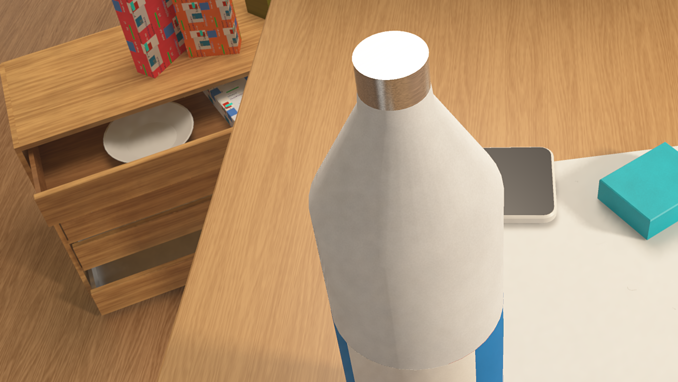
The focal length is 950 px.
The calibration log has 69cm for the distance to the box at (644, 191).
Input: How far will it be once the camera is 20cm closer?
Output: 49cm
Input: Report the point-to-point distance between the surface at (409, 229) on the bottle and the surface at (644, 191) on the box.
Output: 35.5cm
